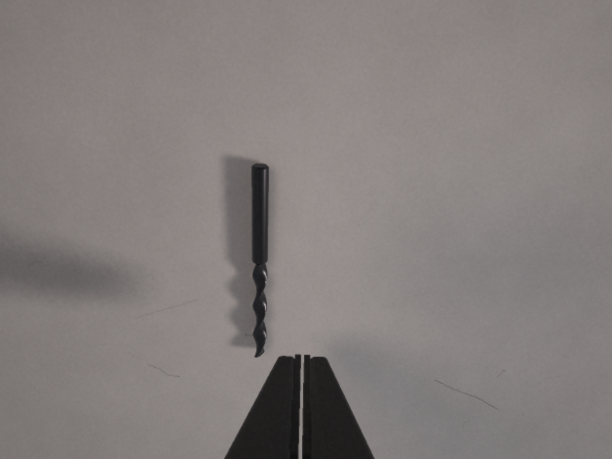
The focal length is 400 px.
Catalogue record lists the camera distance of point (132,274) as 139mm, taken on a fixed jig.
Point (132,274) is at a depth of 139mm.
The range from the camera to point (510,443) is 194mm.
